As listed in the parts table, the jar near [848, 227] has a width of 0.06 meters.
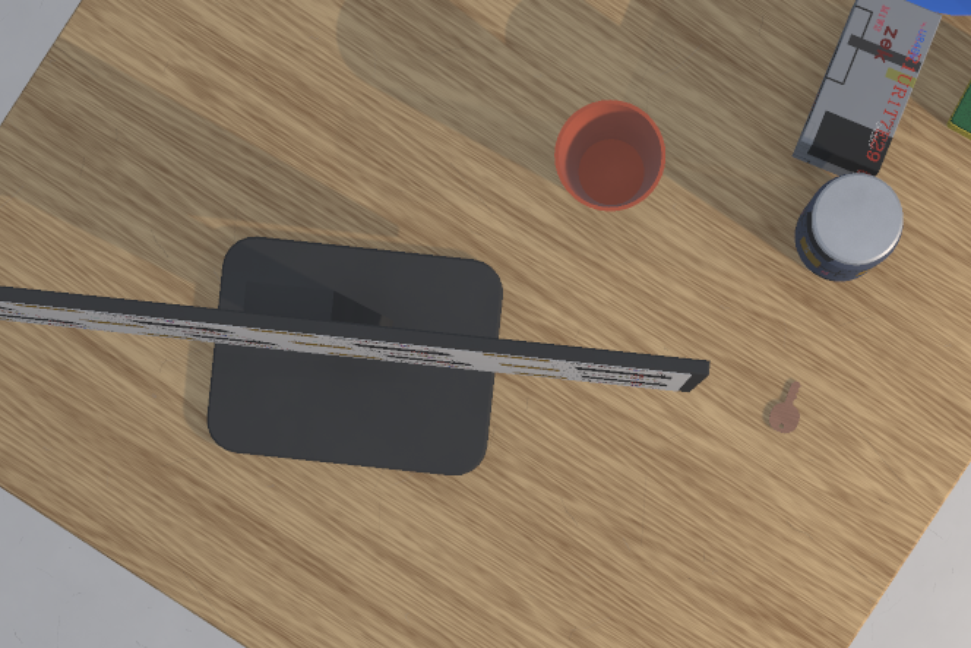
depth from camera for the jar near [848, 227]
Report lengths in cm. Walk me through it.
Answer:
Actual size: about 6.0 cm (your figure)
Endpoints: (815, 193), (882, 261)
Apparent size = sqrt((882 - 815)^2 + (261 - 193)^2) = 95 px
Focal length: about 1740 px
Depth = focal length * actual size / apparent size = 1740 * 6.0 / 95 = 109.9 cm
